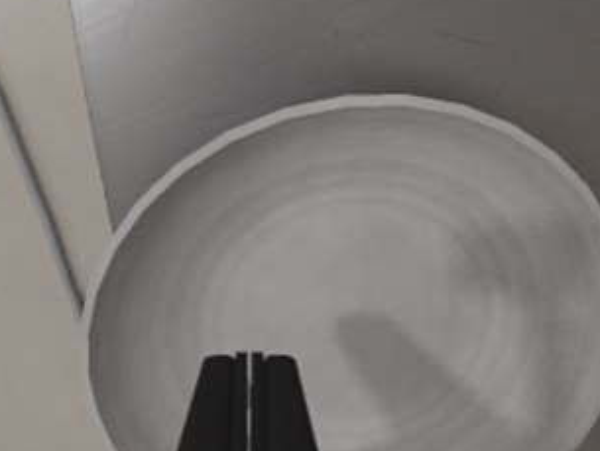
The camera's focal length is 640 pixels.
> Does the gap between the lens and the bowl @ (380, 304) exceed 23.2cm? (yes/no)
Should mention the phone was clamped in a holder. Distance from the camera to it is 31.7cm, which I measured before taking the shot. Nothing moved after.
yes
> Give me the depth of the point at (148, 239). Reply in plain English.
It's 26.2cm away.
